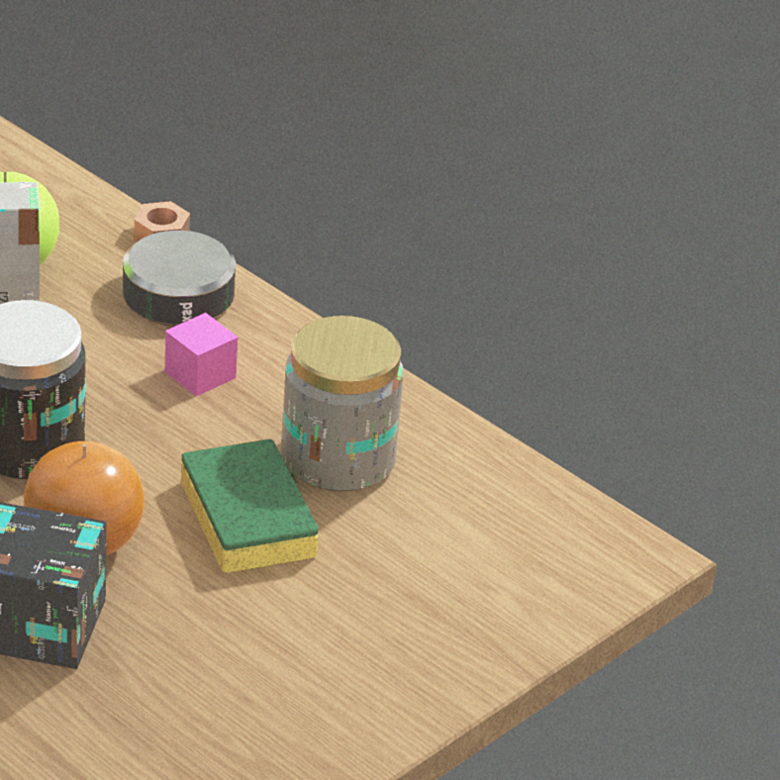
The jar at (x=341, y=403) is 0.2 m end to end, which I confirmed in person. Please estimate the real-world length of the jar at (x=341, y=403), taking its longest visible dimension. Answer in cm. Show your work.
Actual size = 20.0 cm (your figure)
So the length is 20.0 cm.
